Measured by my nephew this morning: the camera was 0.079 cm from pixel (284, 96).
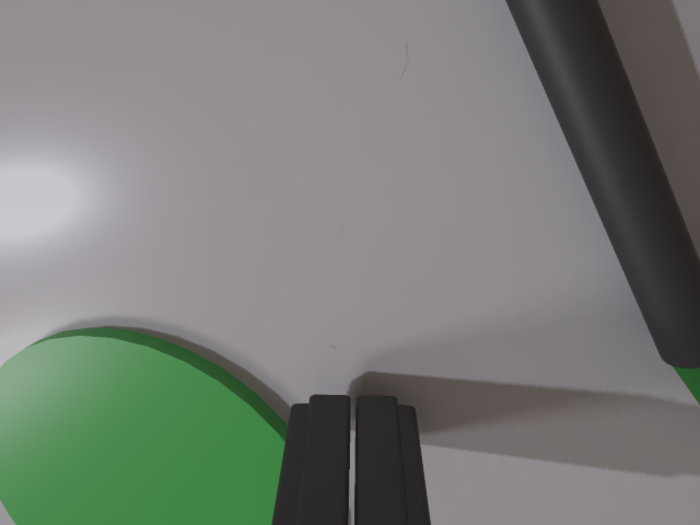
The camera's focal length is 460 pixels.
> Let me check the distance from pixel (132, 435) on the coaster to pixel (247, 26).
~0.096m.
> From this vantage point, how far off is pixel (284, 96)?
I think there's been a mix-up: it looks like 0.079m, not 0.079 cm.
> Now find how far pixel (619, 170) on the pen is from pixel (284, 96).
~0.054m.
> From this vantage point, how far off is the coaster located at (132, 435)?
~0.112m.
